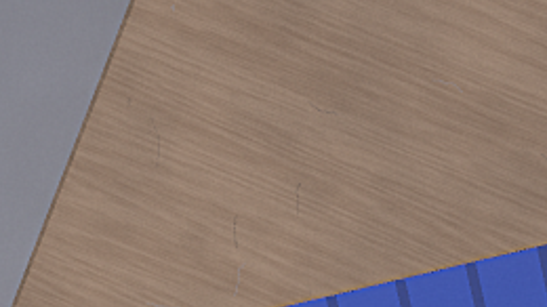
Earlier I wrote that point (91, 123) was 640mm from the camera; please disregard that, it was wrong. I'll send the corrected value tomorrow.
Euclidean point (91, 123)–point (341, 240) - 99mm
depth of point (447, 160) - 258mm
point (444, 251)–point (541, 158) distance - 45mm
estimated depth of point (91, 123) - 247mm
